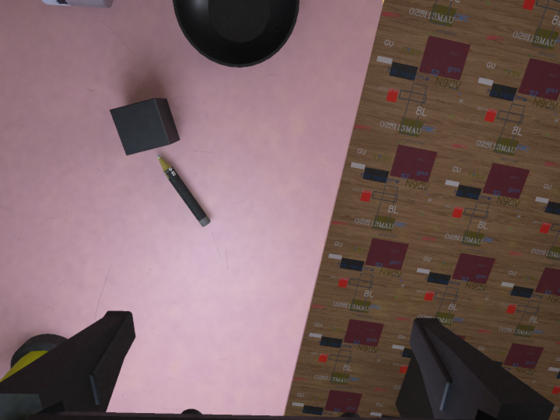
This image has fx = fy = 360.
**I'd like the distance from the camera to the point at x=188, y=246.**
Around 0.458 m

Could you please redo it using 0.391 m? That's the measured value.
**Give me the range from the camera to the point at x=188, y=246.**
0.391 m

